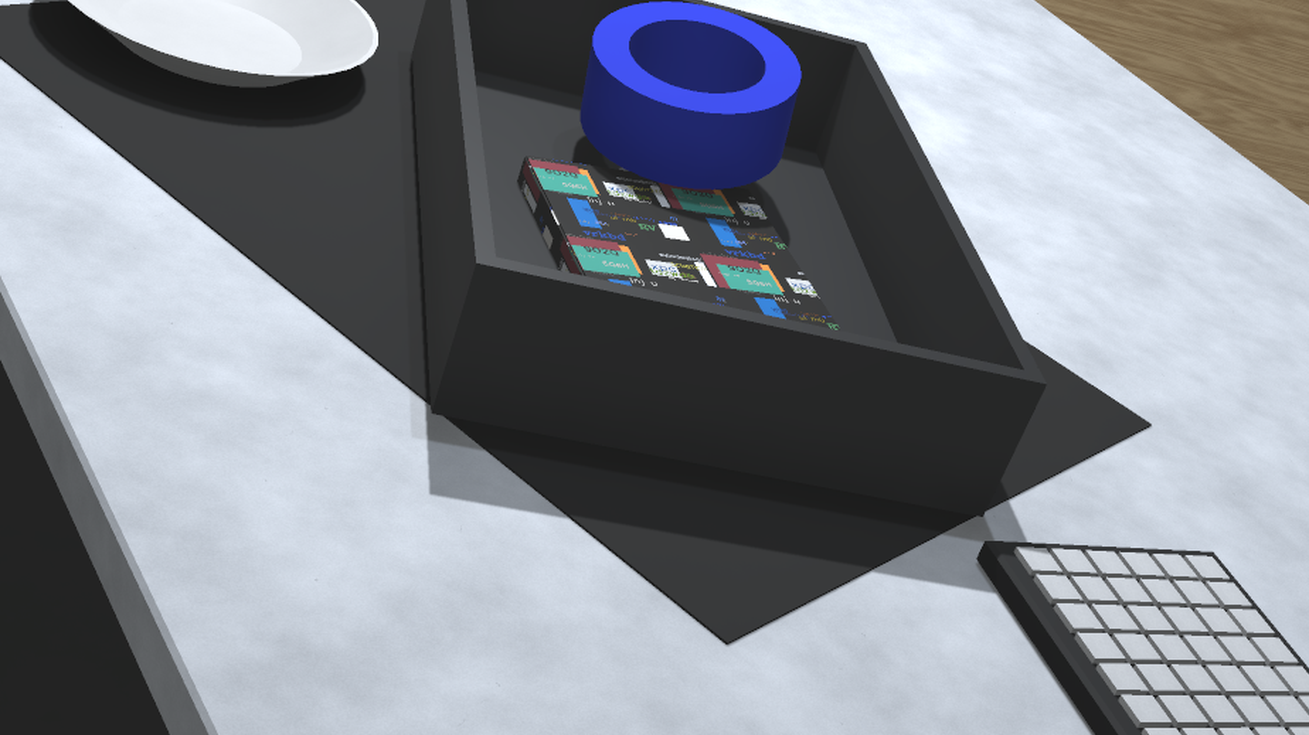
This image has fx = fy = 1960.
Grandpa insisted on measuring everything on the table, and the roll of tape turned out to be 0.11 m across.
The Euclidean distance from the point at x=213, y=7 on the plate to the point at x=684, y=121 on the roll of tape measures 0.277 m.
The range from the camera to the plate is 1.077 m.
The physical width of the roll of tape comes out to 0.11 m.
